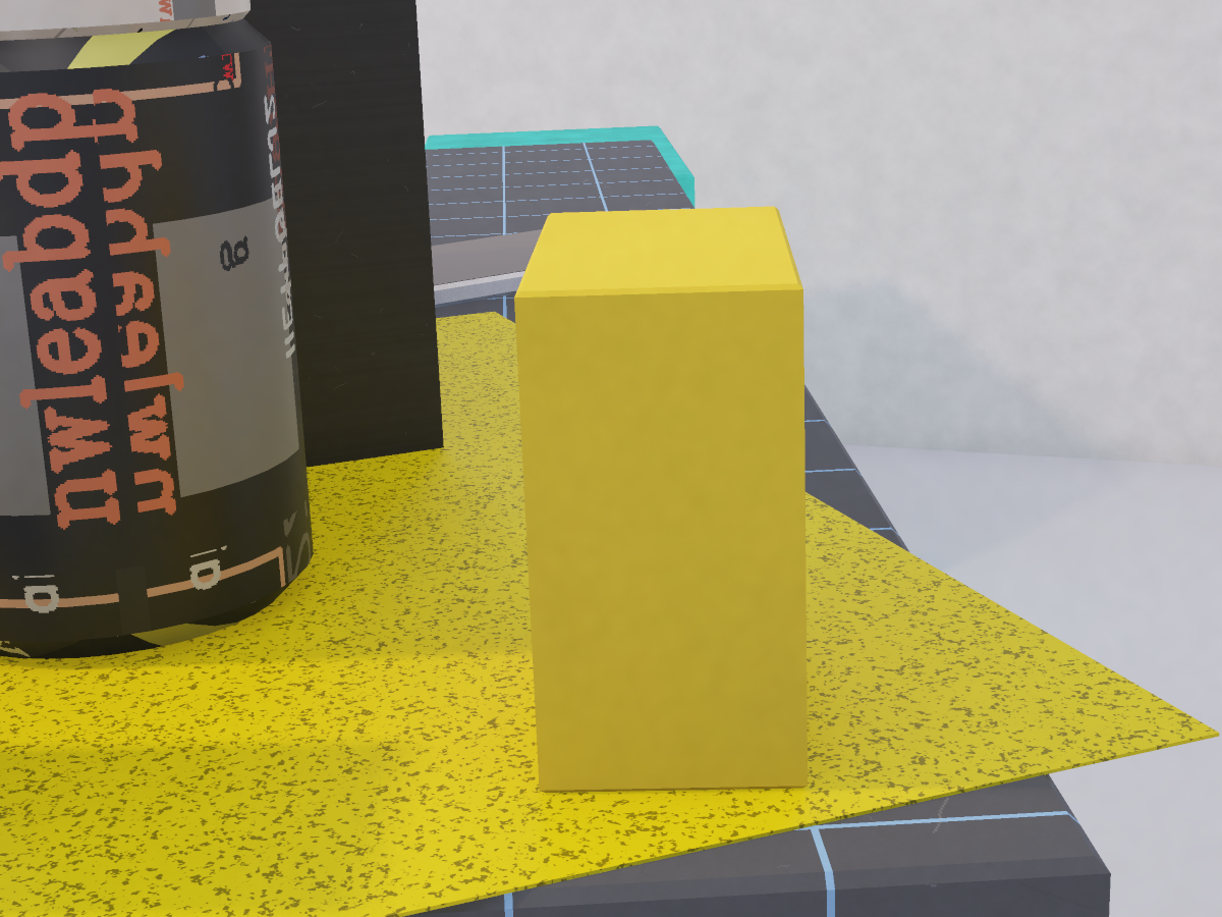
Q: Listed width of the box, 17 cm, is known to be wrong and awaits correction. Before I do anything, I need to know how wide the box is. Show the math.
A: Distance ≈ 30.3 cm
Edge pixels: (524, 502), (804, 496)
Size in the image = √((804 - 524)² + (502 - 496)²) = 280 px
Focal length ≈ 1930 px
Physical size = distance × size in the image / focal length = 30.3 × 280 / 1930 = 4.4 cm
